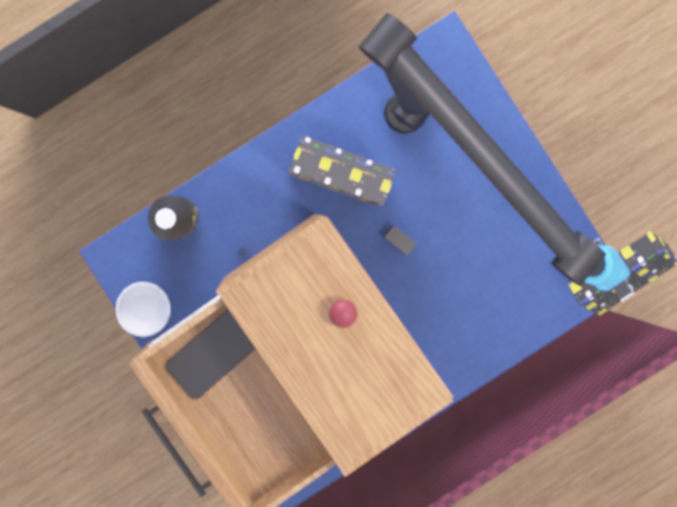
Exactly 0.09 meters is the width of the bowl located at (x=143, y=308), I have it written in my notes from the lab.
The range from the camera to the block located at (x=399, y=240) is 2.47 meters.
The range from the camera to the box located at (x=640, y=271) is 2.27 meters.
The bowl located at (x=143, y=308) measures 0.09 meters across.
